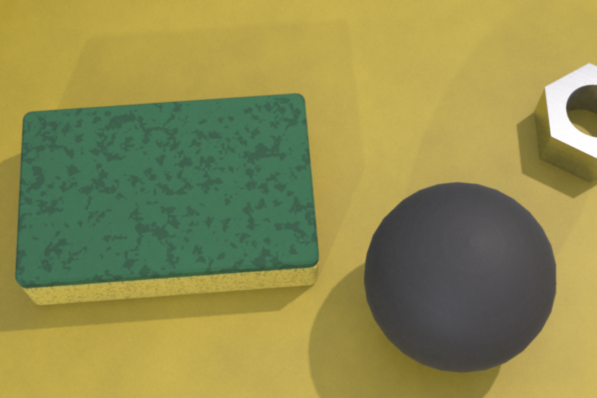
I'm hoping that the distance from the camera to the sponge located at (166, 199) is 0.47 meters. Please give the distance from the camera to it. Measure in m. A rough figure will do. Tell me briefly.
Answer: 0.35 meters or so.
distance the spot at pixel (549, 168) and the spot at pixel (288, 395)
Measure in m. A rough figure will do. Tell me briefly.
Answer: The distance is about 0.14 meters.
